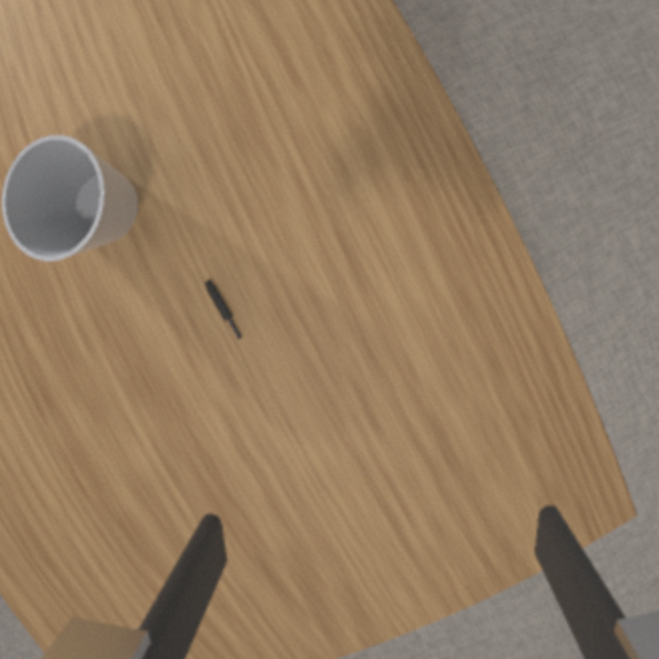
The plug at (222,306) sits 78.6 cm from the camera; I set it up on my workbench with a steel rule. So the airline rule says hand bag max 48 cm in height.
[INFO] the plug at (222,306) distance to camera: 78.6 cm
